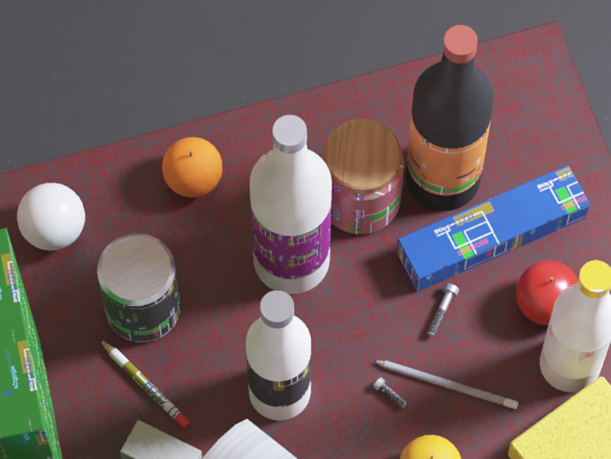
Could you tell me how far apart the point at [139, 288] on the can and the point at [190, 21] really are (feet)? 4.3 feet
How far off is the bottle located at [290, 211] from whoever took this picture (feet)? 7.2 feet
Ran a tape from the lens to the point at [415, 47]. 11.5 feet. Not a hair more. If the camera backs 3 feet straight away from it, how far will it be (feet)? 14.5 feet
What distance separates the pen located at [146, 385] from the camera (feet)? 7.7 feet
